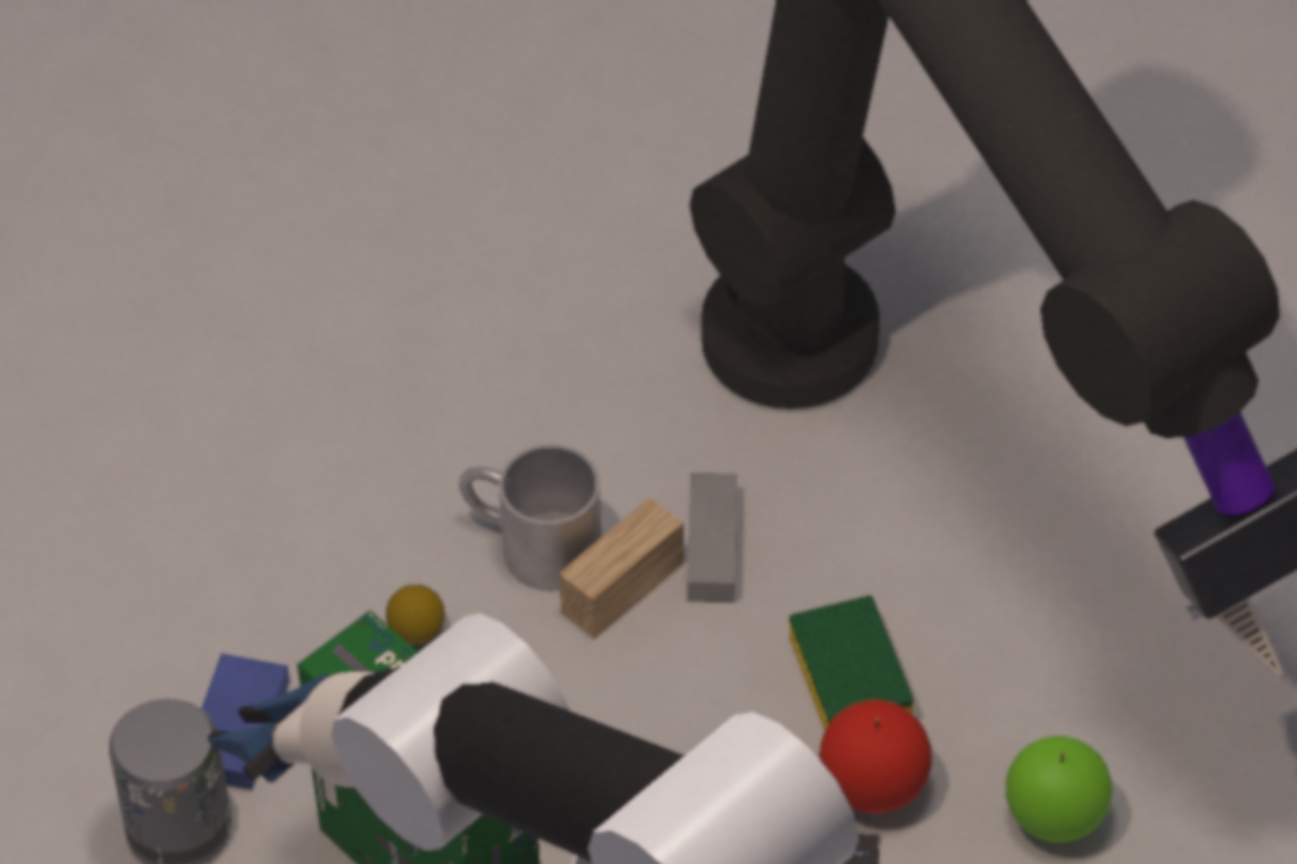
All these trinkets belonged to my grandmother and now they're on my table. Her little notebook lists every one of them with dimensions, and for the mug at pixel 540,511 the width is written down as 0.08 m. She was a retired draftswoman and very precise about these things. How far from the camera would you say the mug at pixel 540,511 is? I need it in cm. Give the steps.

Actual span ~ 8.0 cm (as stated)
Edges: (503, 535), (598, 475)
Apparent span = sqrt((598 - 503)**2 + (535 - 475)**2) = 112 px
Focal length ~ 4220 px
Depth = focal length * actual span / apparent span = 4220 * 8.0 / 112 = 301.4 cm
